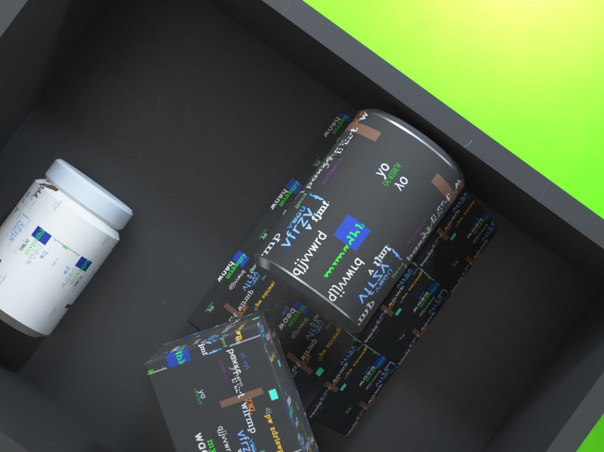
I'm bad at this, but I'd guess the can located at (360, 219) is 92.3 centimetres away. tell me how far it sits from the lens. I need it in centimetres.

77 centimetres

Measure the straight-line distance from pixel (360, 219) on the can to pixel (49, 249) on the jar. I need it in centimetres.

21.7 centimetres

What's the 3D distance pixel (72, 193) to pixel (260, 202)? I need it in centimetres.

13 centimetres

